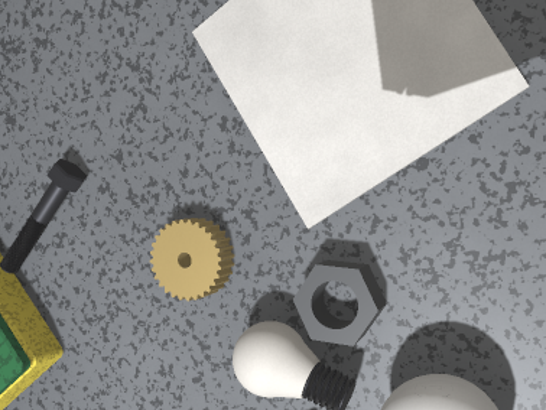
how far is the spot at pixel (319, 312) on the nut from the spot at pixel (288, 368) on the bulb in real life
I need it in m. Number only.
0.02

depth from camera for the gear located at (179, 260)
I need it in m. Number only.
0.23

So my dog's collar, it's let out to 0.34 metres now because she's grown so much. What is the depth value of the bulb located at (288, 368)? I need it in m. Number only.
0.2

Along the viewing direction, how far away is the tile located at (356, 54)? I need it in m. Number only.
0.21

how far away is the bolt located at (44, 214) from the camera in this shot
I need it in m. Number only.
0.25

